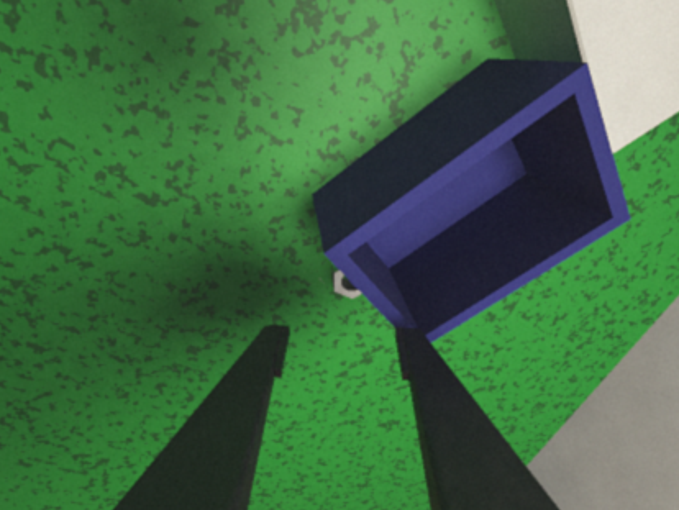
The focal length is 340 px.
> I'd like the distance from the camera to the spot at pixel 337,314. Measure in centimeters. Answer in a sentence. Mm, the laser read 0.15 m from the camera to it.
That's 15 cm.
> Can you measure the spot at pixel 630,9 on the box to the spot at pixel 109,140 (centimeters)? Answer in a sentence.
I get 14 cm.
